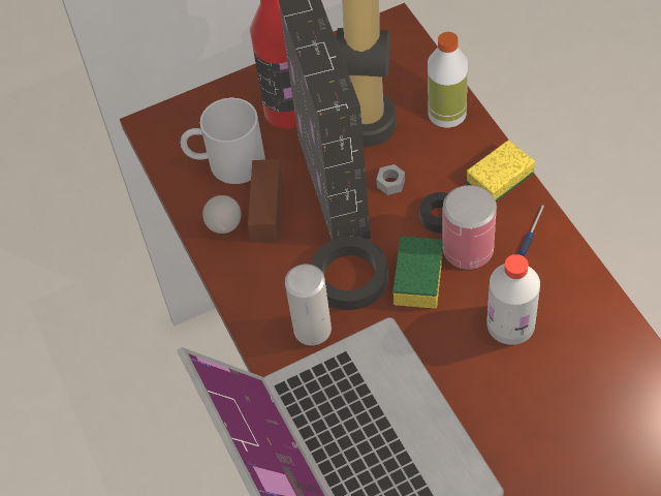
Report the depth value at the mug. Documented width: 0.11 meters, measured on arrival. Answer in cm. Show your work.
Physical span = 11.0 cm (from the question)
Opposite edges: (201, 116), (258, 159)
Span in the image = sqrt((258 - 201)^2 + (159 - 116)^2) = 71 px
Focal length ≈ 1240 px
Distance = focal length * physical span / span in the image = 1240 * 11.0 / 71 = 192.1 cm
